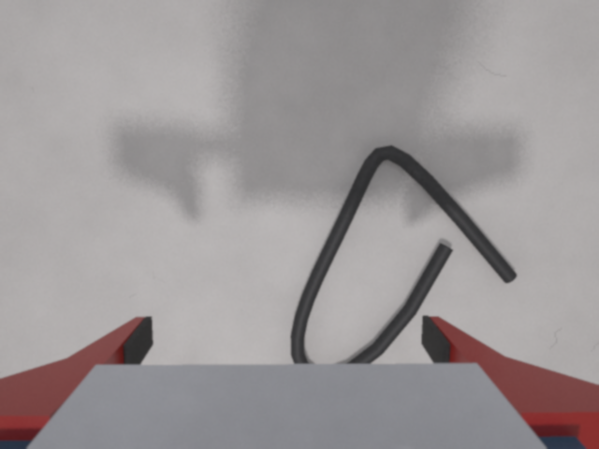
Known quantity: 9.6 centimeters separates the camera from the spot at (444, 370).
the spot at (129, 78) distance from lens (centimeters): 24.8
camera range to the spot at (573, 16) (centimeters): 24.3
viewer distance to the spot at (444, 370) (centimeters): 9.6
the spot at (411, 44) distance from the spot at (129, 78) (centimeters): 13.5
